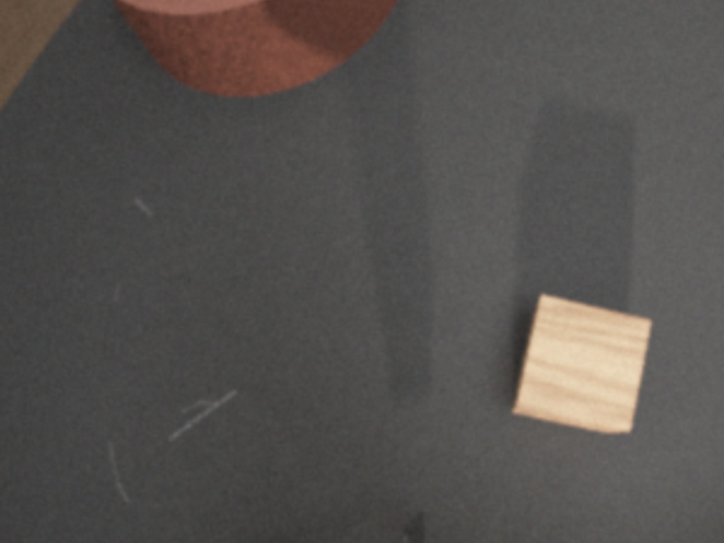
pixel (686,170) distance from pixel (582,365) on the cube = 7.8 cm
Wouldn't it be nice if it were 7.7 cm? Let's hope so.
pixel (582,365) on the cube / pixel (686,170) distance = 7.8 cm
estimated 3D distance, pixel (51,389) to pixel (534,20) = 19.3 cm
